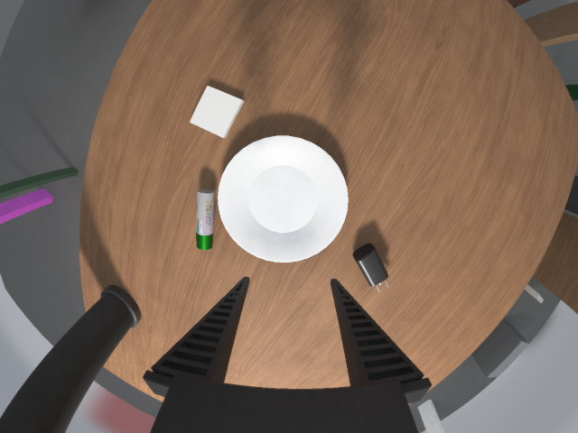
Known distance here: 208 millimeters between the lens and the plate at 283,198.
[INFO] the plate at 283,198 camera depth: 208 millimeters
